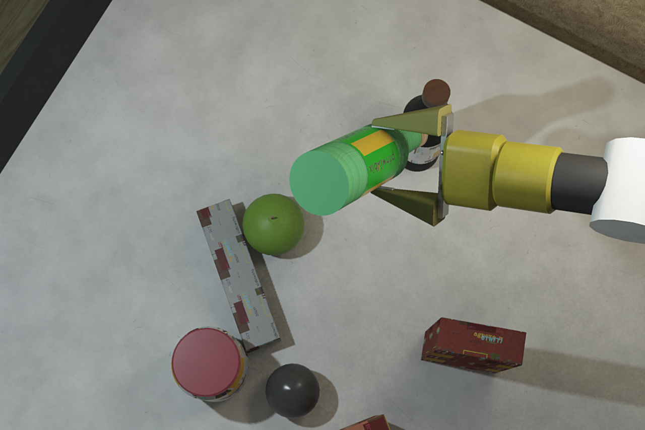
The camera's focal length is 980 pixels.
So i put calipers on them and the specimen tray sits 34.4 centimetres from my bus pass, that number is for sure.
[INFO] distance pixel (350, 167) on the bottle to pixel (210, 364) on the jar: 36.9 centimetres.
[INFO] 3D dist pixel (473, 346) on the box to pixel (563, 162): 28.1 centimetres.
